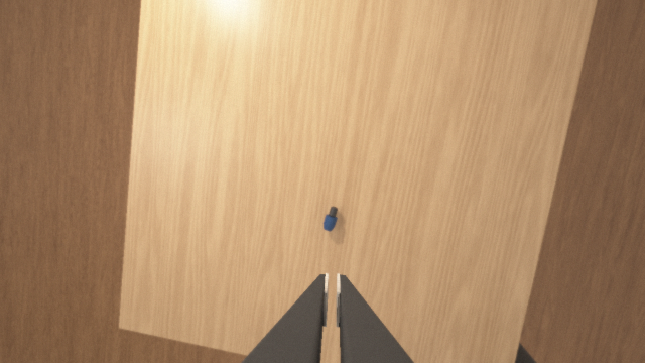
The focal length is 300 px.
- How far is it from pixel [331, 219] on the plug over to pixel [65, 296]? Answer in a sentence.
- A string stretched from pixel [331, 219] on the plug to pixel [65, 296] would measure 1506 mm.
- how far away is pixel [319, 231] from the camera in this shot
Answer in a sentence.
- The range from the camera to pixel [319, 231] is 451 mm.
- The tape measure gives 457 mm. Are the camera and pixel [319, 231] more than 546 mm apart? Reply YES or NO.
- NO.
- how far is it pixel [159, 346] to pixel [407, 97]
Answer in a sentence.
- The distance from pixel [159, 346] to pixel [407, 97] is 1460 mm.
